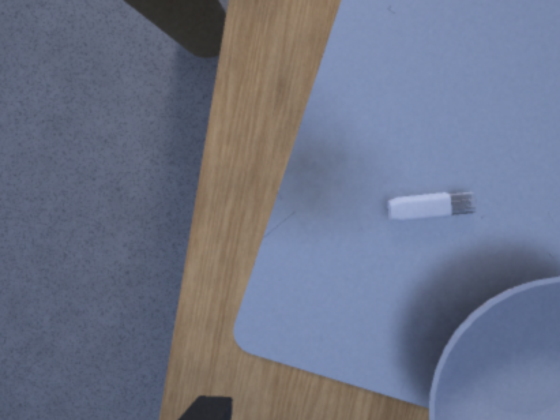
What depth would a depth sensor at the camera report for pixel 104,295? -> Relative to the camera, pixel 104,295 sits at a depth of 97.4 cm.
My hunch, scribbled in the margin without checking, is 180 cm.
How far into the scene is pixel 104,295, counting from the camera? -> The camera is separated from pixel 104,295 by 97.4 cm.
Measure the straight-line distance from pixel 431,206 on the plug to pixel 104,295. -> Pixel 431,206 on the plug and pixel 104,295 are 80.7 cm apart.
